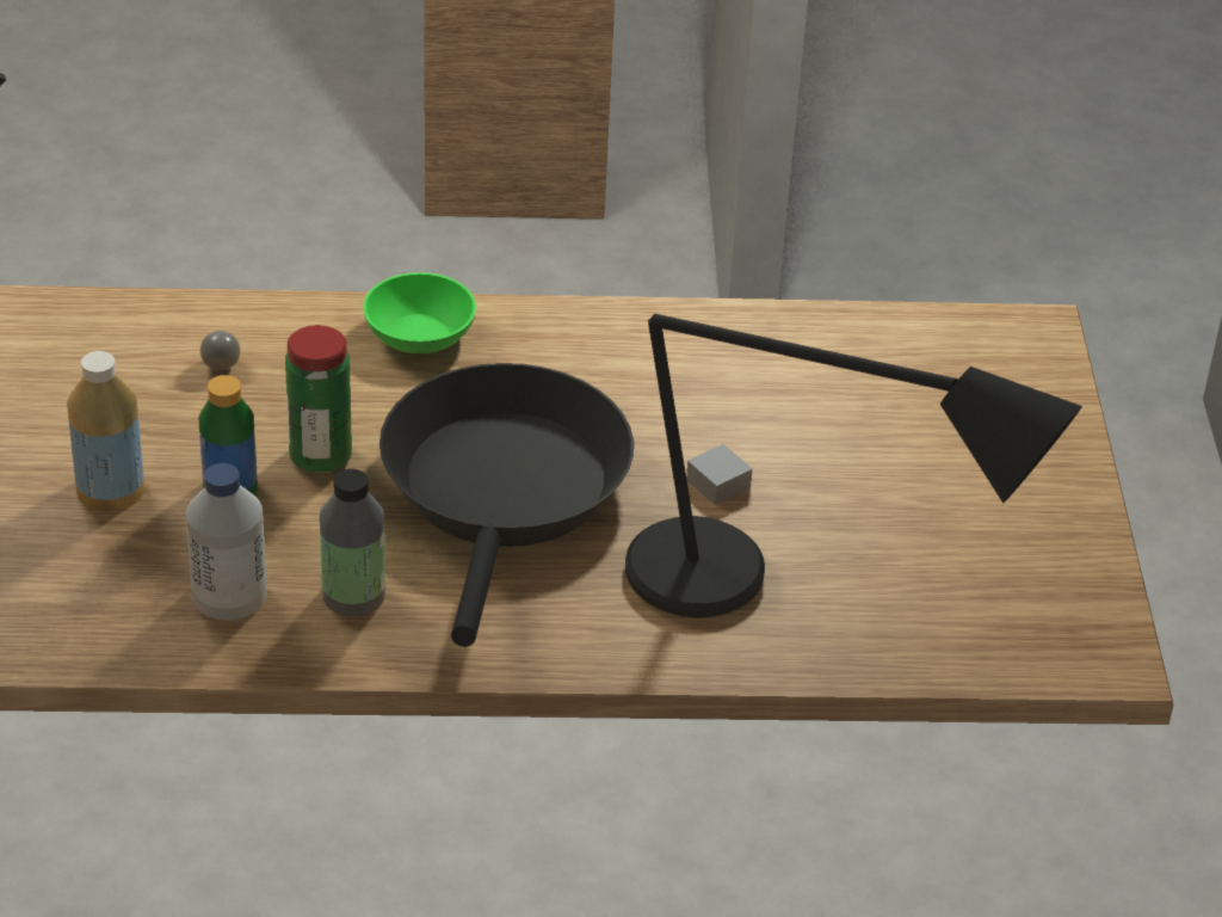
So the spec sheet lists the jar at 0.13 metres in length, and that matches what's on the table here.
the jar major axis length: 0.13 metres
